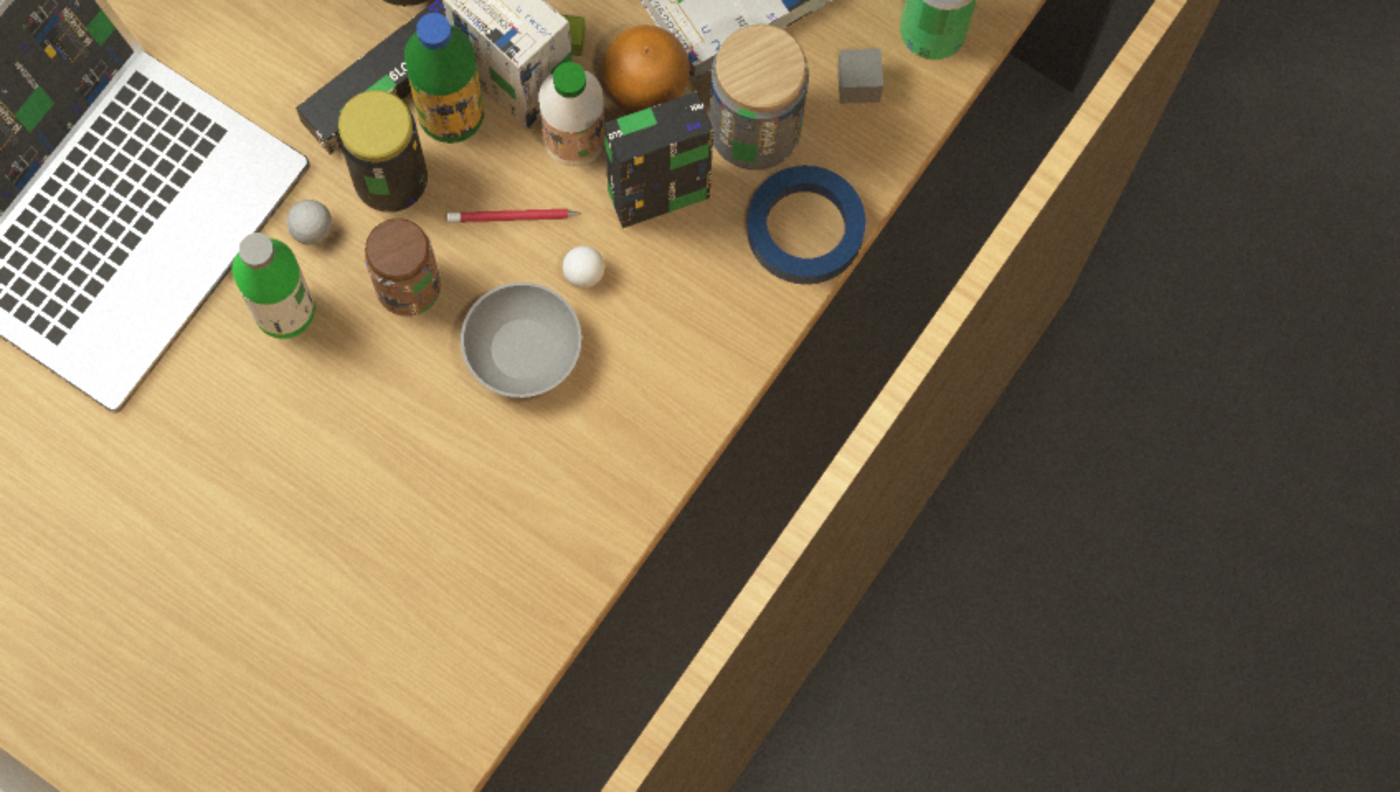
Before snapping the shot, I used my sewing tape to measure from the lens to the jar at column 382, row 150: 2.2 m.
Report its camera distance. 2.2 m
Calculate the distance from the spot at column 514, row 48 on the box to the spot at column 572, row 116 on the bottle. about 0.08 m
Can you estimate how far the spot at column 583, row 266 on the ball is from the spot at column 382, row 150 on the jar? about 0.22 m
